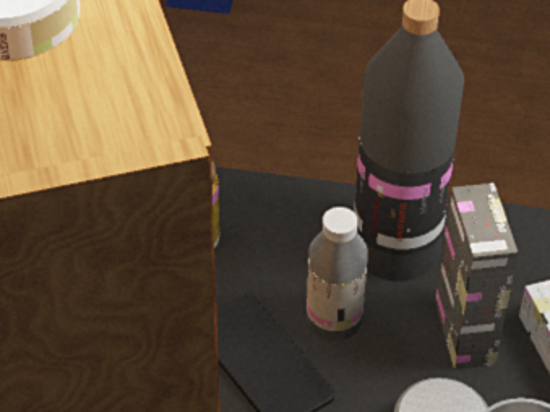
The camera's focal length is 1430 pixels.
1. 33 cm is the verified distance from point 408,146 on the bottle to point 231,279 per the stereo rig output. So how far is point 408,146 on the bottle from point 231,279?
It's 33 cm.
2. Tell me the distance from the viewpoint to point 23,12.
Depth: 113.5 cm.
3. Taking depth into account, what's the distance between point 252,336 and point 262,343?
1.6 cm
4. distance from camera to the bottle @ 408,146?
169.4 cm from the camera.
